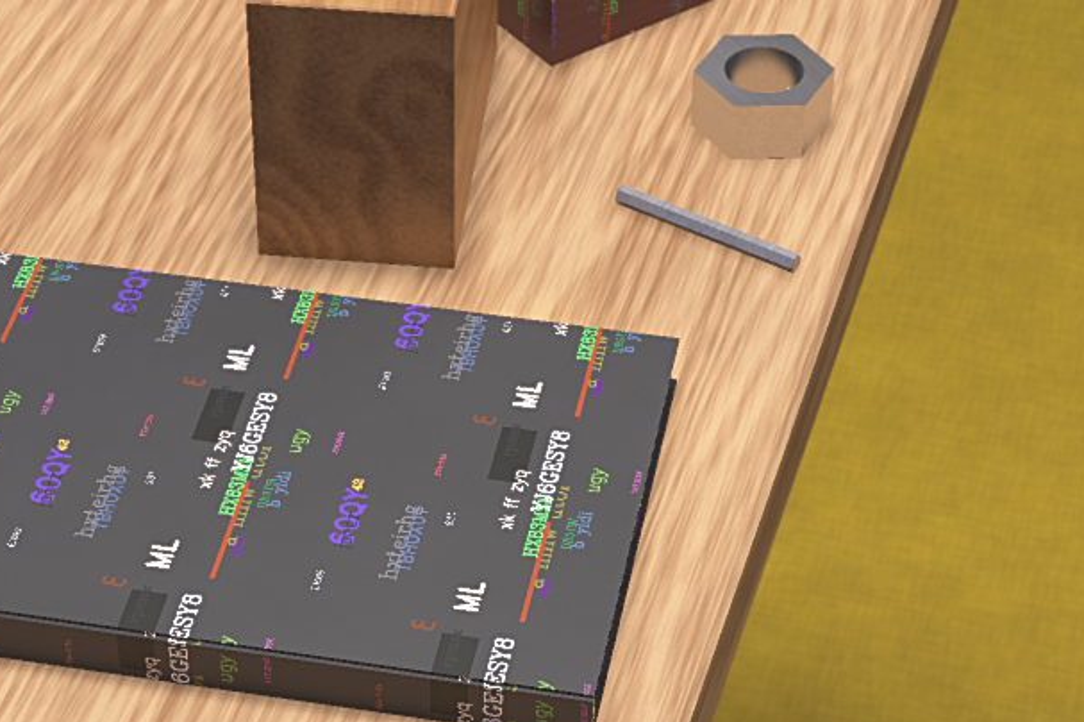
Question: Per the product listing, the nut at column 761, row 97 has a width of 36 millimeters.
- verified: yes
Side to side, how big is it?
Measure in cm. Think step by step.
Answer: Physical size = 3.6 cm (given)
So the width is 3.6 cm.
